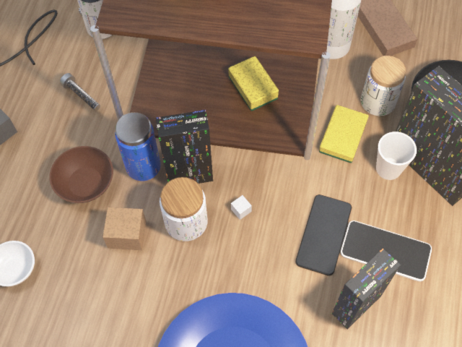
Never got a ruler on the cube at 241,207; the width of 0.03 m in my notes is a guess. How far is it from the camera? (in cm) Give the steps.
Physical span ≈ 3.2 cm
Endpoints: (234, 213), (247, 202)
Span in the image = √((247 - 234)² + (213 - 202)²) = 17 px
Focal length ≈ 680 px
Depth = focal length · physical span / span in the image = 680 · 3.2 / 17 = 128.0 cm
